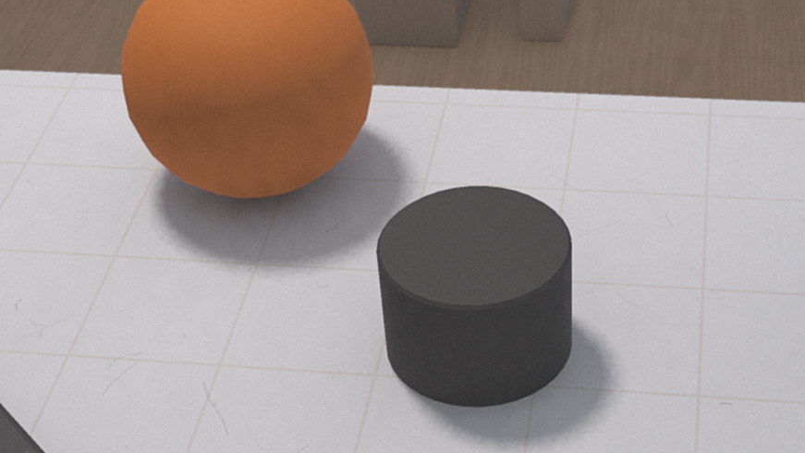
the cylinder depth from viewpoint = 352 mm
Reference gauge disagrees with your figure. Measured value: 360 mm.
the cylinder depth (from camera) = 360 mm
